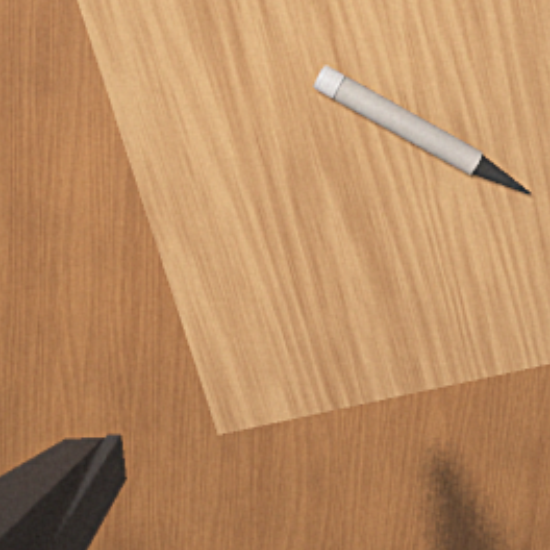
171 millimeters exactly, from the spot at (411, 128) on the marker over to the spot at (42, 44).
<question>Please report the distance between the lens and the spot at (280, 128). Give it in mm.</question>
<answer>372 millimeters.</answer>
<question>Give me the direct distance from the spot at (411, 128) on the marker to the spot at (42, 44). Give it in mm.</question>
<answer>171 millimeters</answer>
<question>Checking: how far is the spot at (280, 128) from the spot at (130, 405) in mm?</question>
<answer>Straight line: 160 millimeters.</answer>
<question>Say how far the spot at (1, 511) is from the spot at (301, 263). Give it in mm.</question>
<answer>Straight line: 304 millimeters.</answer>
